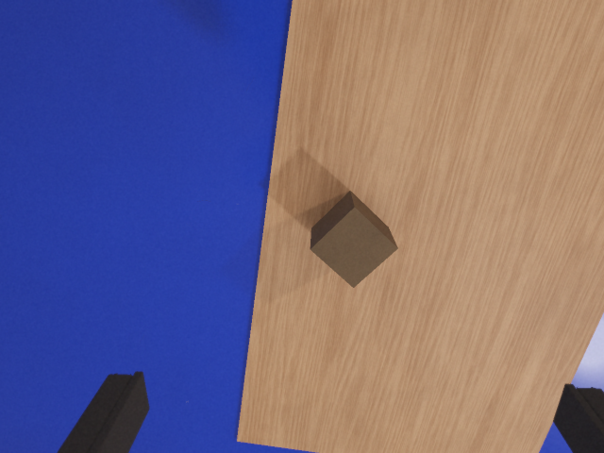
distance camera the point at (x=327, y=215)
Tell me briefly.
Maybe 21.6 centimeters.
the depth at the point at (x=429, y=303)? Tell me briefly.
Estimated at 23.7 centimeters.
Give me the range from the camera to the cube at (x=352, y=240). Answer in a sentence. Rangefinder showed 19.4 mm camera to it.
I think there's been a mix-up: it looks like 19.4 centimeters, not 19.4 mm.
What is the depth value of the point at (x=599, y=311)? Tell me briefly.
23.5 centimeters from the camera.
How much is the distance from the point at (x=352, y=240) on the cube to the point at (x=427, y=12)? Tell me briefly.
Around 10.9 centimeters.
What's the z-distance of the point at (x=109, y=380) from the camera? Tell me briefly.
Depth: 10.5 centimeters.
